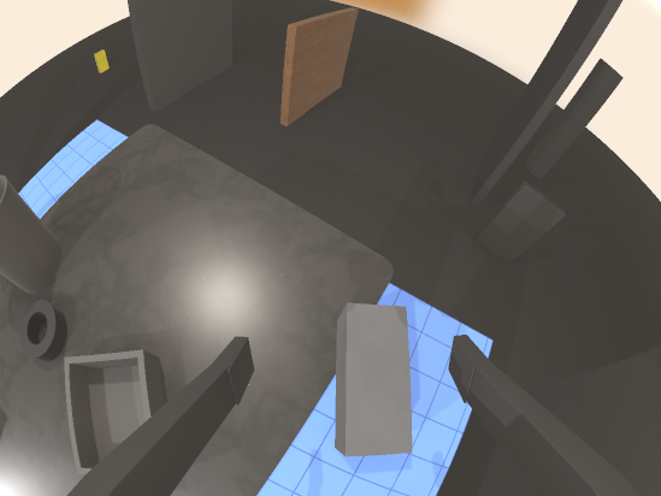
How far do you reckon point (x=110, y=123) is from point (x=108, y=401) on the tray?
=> Roughly 80.5 inches.
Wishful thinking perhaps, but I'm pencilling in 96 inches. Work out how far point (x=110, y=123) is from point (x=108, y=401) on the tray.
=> Roughly 80.5 inches.
